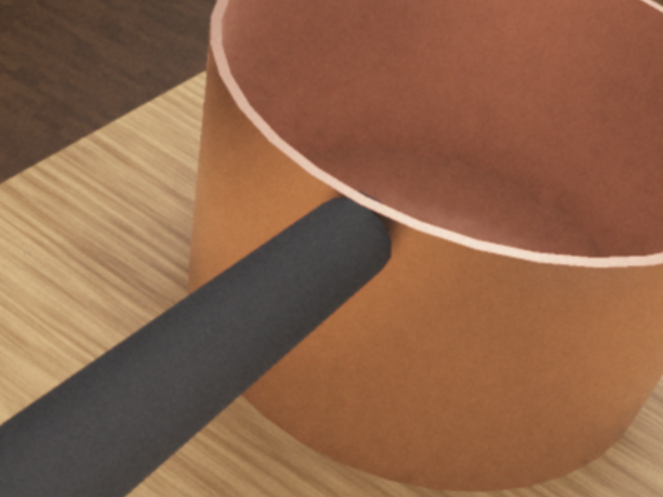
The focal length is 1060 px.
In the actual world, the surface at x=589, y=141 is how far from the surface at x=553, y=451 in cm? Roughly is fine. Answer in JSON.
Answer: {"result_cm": 14}
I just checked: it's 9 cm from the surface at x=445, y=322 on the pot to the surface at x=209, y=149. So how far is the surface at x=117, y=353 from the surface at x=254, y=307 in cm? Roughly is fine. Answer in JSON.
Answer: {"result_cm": 3}
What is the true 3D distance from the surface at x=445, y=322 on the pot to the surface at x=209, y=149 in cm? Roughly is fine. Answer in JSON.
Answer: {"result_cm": 9}
